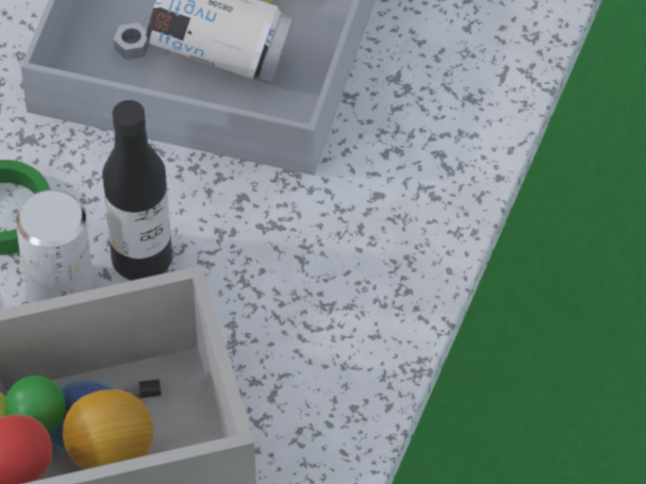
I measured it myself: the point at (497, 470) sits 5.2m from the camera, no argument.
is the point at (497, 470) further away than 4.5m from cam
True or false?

true

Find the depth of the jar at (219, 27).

about 4.5m

